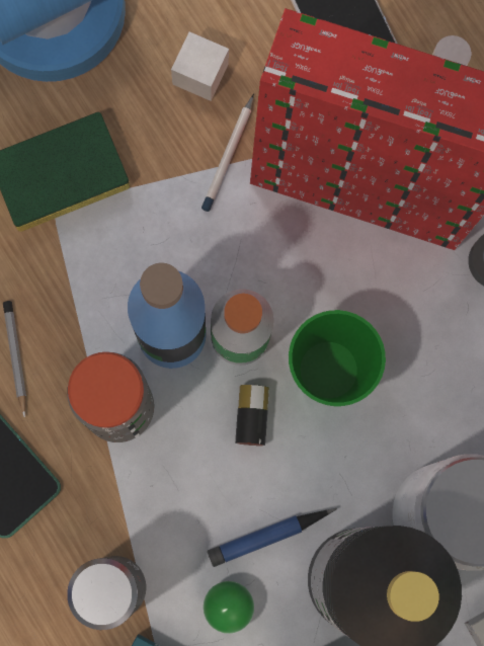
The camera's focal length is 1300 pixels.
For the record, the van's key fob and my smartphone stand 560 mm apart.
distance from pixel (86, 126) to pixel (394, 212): 280 mm
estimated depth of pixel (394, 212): 1101 mm
